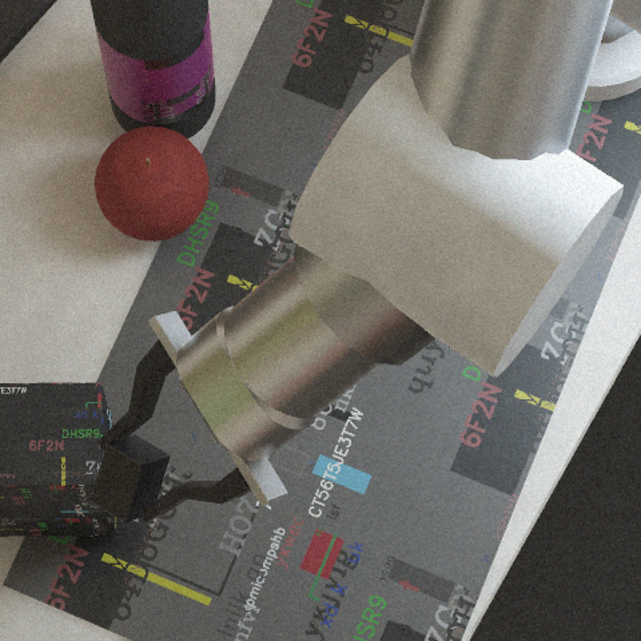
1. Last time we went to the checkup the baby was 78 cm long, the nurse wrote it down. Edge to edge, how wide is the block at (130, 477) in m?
The true width of the block at (130, 477) is 0.03 meters.
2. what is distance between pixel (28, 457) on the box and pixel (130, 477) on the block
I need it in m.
As the crow flies, pixel (28, 457) on the box to pixel (130, 477) on the block is 0.2 meters.
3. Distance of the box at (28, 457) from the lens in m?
The distance from the camera to the box at (28, 457) is 1.39 meters.
